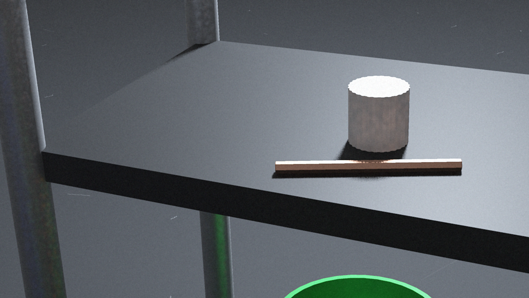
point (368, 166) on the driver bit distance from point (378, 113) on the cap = 26 millimeters
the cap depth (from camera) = 404 millimeters
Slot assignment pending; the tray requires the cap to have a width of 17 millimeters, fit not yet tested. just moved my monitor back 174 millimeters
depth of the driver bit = 392 millimeters
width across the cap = 26 millimeters
